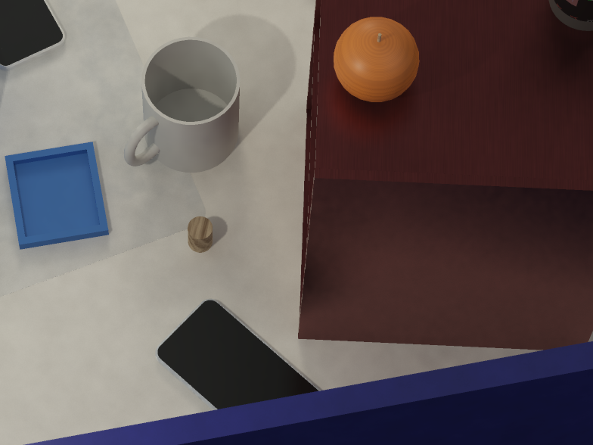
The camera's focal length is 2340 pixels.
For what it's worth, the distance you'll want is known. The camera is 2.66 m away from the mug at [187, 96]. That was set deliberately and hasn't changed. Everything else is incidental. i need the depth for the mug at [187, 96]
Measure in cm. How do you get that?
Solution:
Depth ~ 266.0 cm (given)
There's nothing to calculate: the depth is 266.0 cm.
